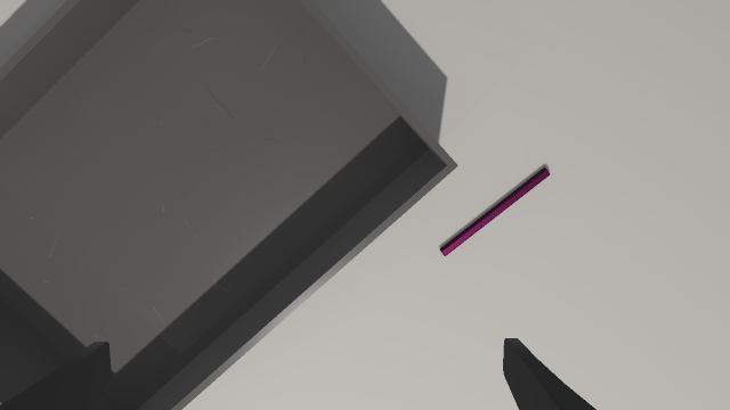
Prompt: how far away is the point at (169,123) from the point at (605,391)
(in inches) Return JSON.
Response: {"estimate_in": 10.1}

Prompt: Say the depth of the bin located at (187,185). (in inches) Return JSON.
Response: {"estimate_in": 12}

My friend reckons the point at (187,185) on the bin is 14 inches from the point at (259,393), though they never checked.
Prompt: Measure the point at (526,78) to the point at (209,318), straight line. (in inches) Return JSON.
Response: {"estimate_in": 7.5}

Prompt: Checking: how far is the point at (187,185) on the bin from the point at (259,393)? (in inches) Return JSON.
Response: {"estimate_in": 4.4}

